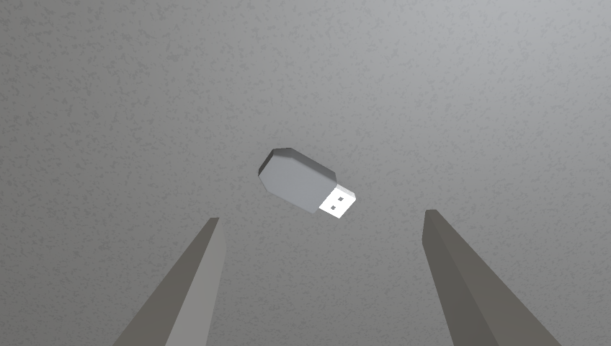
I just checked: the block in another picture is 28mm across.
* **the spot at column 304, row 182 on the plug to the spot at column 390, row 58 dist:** 56mm.
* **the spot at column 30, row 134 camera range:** 148mm.
